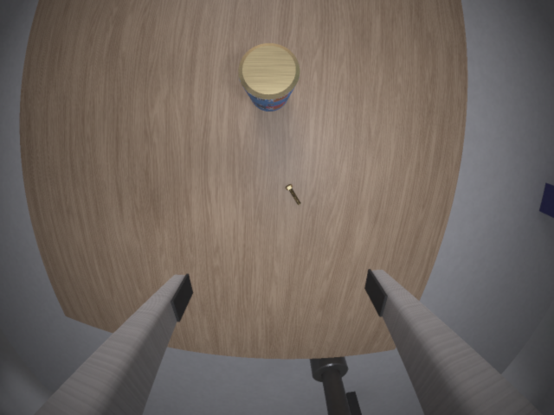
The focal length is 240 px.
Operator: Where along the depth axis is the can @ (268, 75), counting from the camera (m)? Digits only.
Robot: 0.179
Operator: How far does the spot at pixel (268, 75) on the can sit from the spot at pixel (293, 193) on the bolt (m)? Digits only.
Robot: 0.19
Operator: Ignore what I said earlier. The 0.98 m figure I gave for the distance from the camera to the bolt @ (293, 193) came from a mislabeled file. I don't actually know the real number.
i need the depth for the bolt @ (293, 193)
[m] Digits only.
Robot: 0.344
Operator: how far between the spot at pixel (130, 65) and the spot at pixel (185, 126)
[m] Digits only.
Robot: 0.148
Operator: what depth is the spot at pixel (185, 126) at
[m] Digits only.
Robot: 0.315
